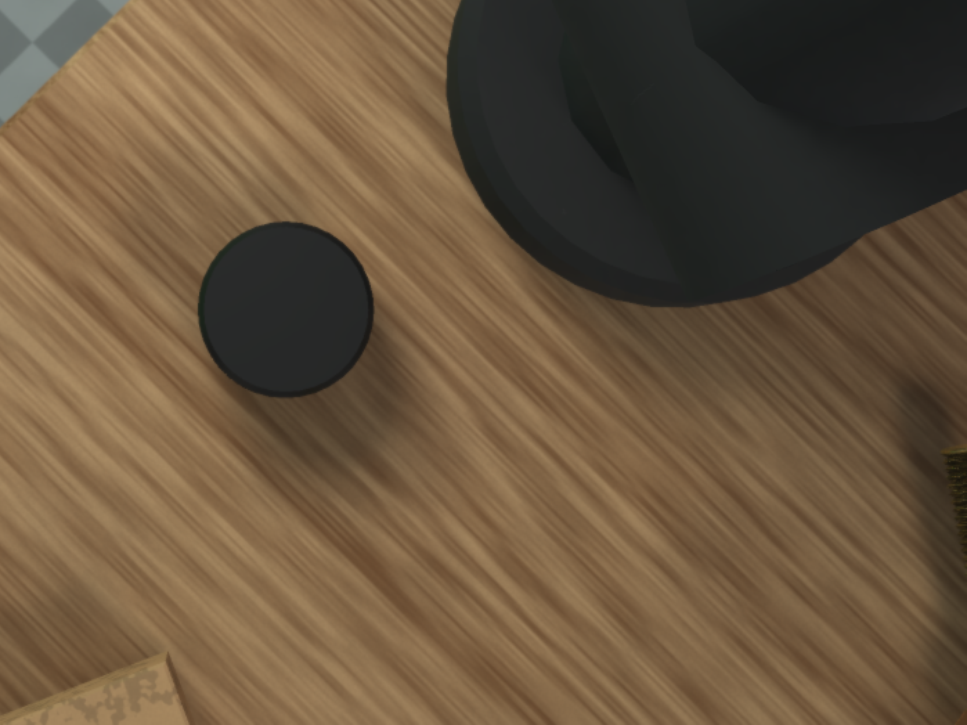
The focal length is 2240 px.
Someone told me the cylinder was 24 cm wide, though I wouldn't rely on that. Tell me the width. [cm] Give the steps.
Depth ≈ 51.3 cm
Edge pixels: (198, 309), (372, 309)
Apparent span = 372 − 198 = 174 px
Physical span = depth × apparent span / focal length = 51.3 × 174 / 2240 = 4.0 cm
